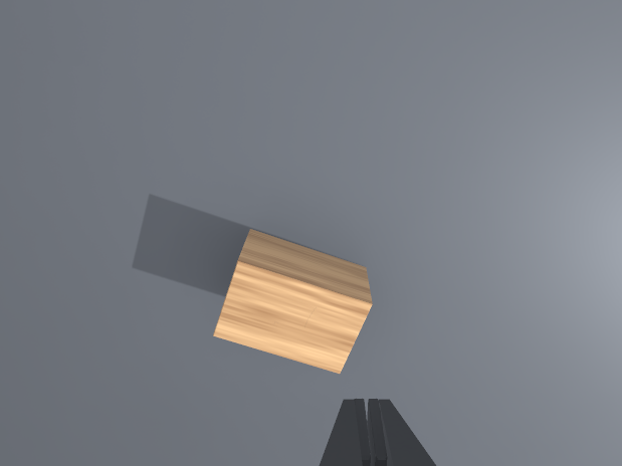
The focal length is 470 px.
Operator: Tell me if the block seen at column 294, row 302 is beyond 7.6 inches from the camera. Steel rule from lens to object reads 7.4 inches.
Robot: No
